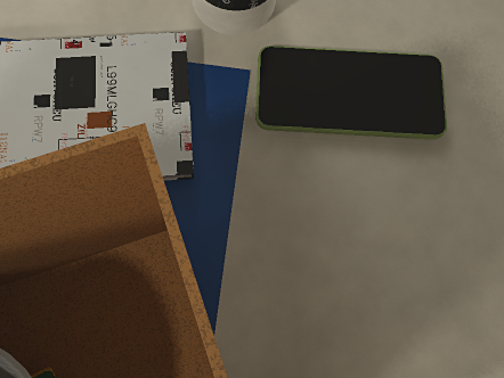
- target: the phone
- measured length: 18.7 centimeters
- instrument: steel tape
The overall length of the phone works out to 18.7 centimeters.
